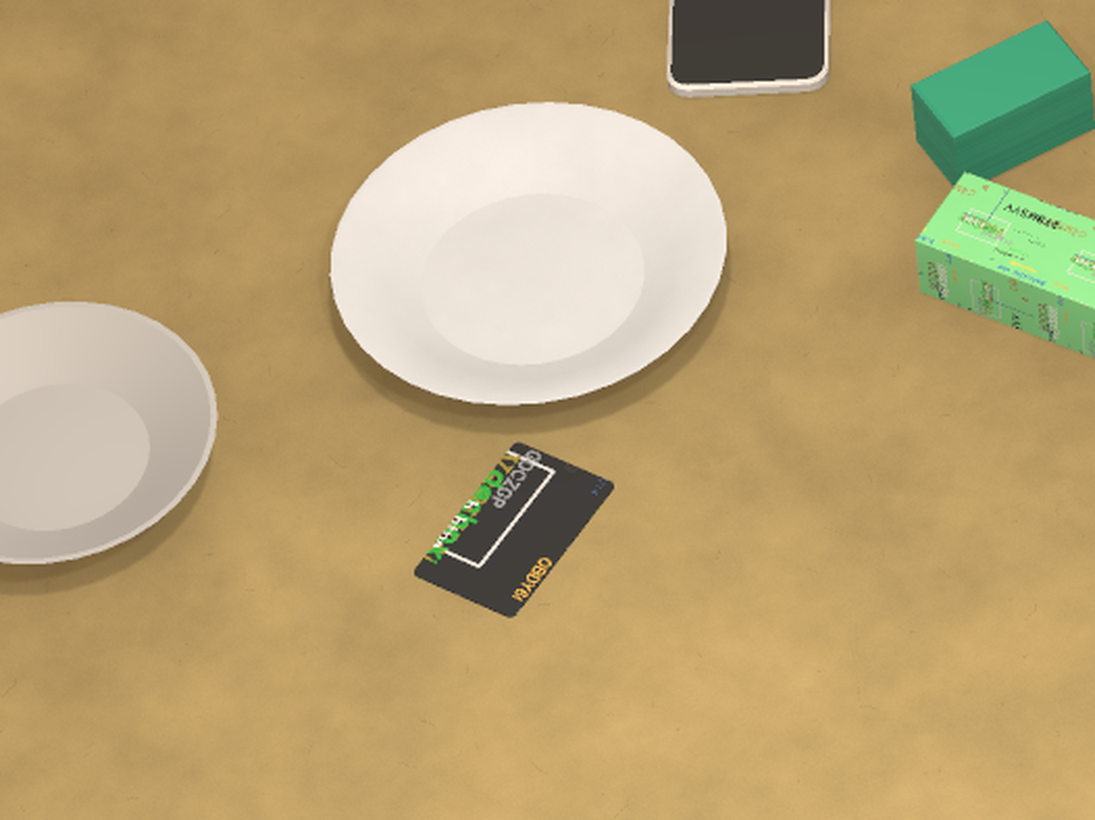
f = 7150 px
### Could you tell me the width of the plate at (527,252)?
0.18 m

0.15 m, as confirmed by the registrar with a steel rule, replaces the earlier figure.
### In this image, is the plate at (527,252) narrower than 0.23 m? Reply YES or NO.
YES

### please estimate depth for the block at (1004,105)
2.69 m

